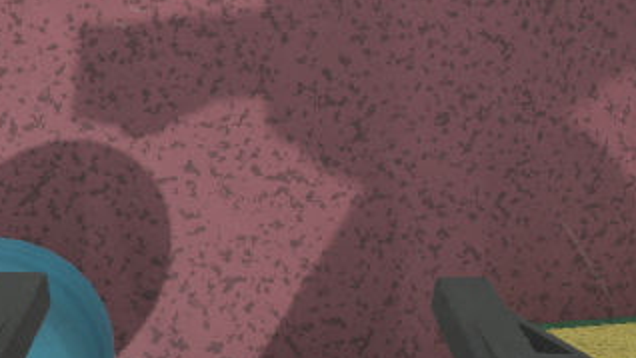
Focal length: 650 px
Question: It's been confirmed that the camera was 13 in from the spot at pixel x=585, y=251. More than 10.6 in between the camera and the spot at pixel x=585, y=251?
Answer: yes

